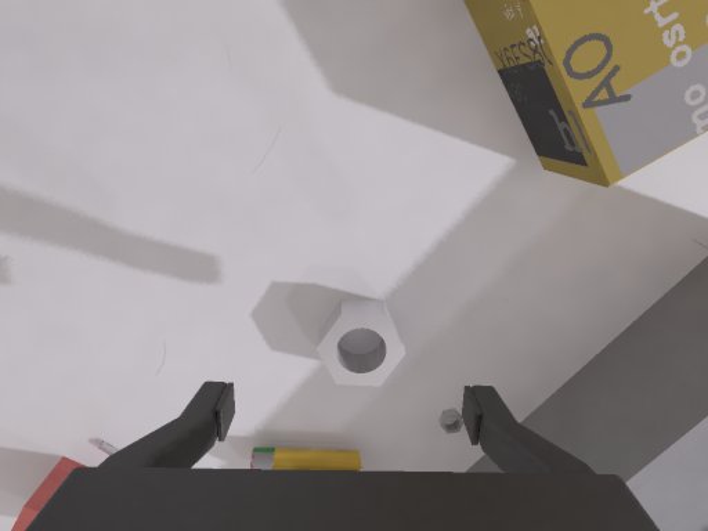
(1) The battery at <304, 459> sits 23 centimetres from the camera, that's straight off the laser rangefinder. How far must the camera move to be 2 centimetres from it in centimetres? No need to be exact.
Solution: Going by the figure you gave, it's 21 centimetres.
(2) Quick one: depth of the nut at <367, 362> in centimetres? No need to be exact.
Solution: 22 centimetres from the camera.
